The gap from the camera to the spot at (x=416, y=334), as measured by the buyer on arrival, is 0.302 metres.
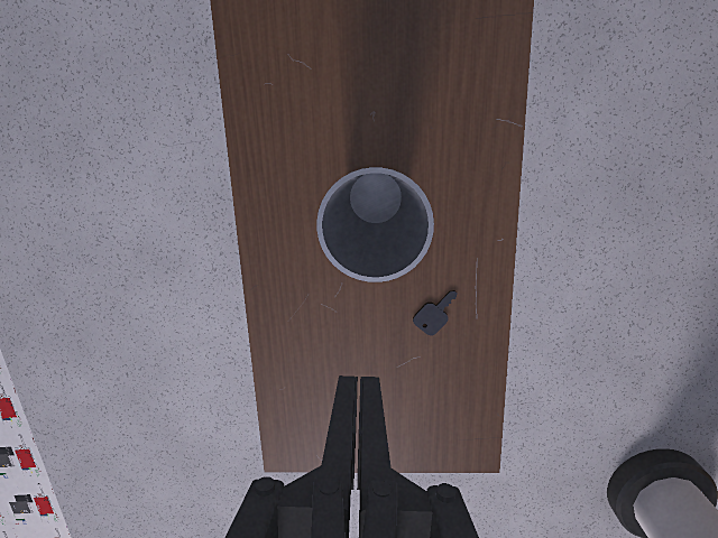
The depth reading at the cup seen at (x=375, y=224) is 0.275 metres.
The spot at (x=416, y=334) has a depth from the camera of 0.302 metres.
